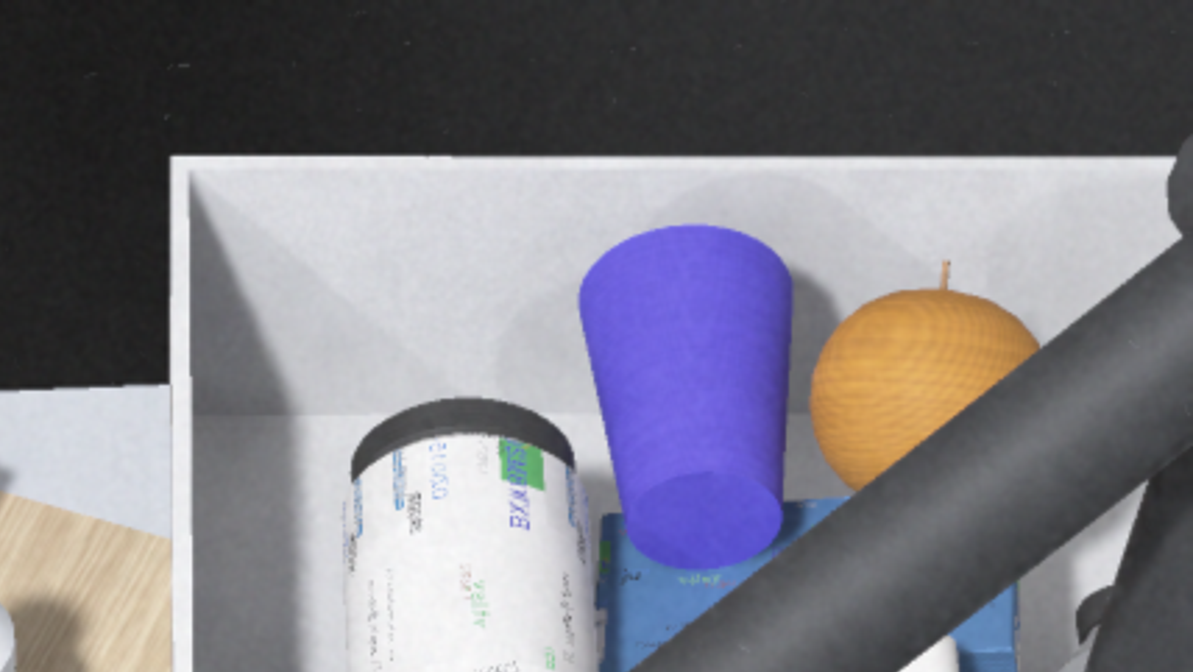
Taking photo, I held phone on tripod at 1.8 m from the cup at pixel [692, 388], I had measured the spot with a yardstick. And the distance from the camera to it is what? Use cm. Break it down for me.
Distance from the camera ≈ 180.0 cm (from the question)
There's nothing to calculate: the depth is 180.0 cm.
